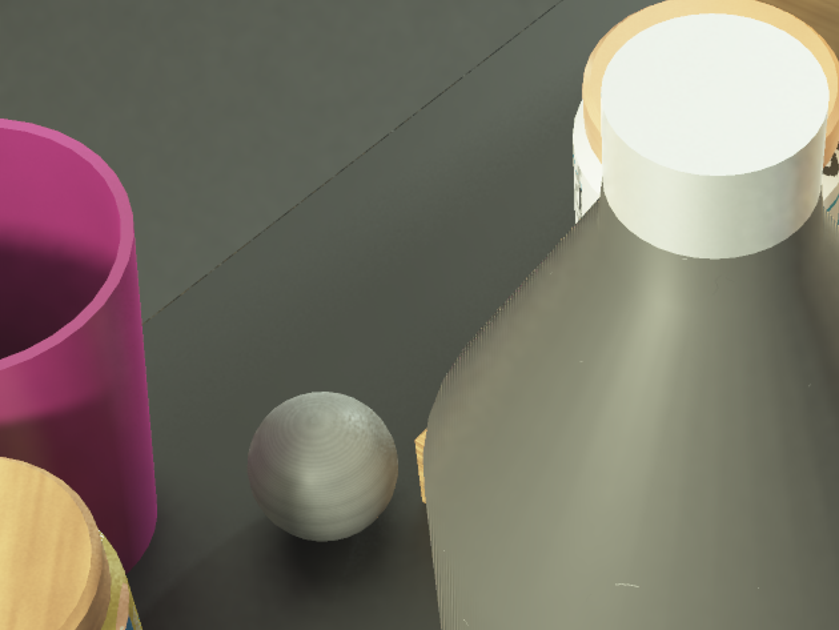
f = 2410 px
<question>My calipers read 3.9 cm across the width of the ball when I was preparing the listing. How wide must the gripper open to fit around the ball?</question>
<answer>The width across the ball works out to 3.9 cm.</answer>
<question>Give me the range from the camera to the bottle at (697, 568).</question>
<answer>Along the camera's viewing axis, the bottle at (697, 568) is 34.8 cm out.</answer>
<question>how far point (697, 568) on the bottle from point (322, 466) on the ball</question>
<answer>A straight line from point (697, 568) on the bottle to point (322, 466) on the ball would be 29.5 cm long.</answer>
